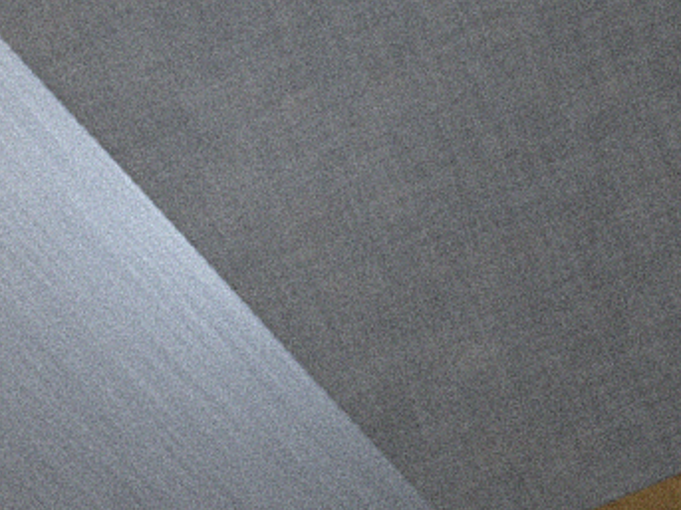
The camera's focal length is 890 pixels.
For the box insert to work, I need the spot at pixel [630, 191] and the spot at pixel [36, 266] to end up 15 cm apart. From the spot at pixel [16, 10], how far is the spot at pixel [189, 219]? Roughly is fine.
8 cm.
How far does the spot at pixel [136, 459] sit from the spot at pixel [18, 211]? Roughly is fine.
9 cm.
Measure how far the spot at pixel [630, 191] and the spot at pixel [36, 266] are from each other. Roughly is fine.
19 cm.
